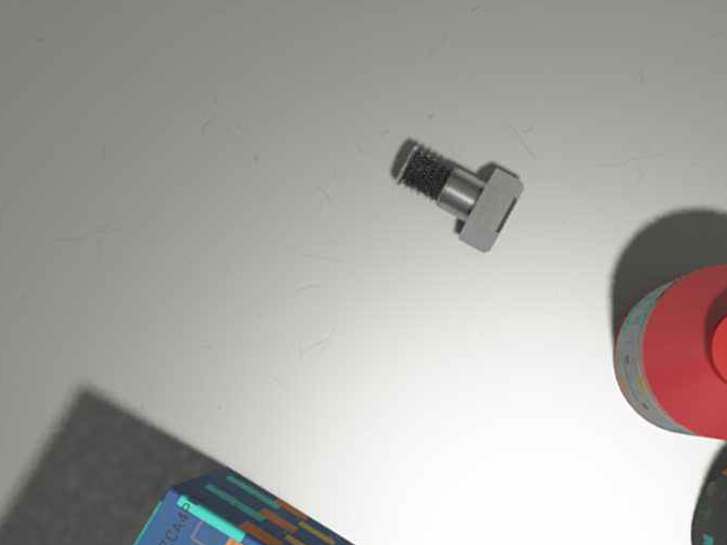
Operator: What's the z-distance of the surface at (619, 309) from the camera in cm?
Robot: The camera is 82.9cm from the surface at (619, 309).
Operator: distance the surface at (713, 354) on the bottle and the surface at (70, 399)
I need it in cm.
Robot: Just about 30.9cm.
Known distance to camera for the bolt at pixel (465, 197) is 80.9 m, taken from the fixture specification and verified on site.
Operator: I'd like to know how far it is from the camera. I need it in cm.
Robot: About 80.9cm, going by the photo. Is 80.9 m a typo?
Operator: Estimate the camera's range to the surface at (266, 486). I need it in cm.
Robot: It's about 82.8cm away.
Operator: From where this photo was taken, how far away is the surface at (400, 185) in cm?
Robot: Approximately 83.6cm.
